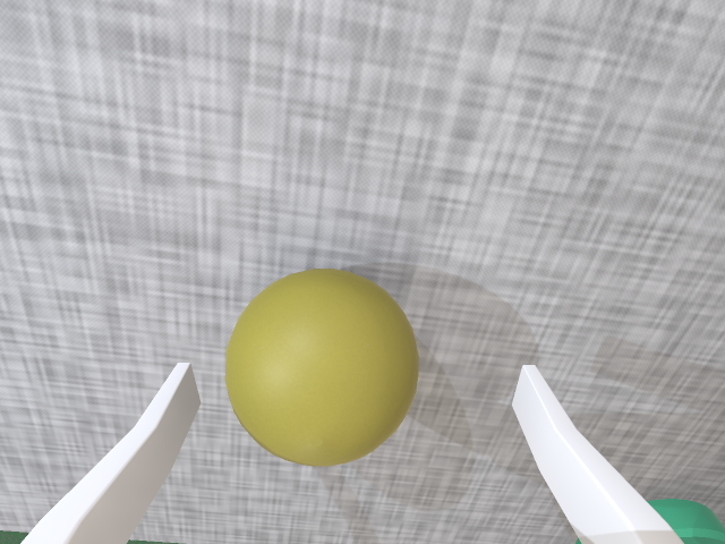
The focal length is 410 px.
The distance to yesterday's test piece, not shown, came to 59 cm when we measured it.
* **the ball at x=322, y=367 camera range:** 11 cm.
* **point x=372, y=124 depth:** 14 cm.
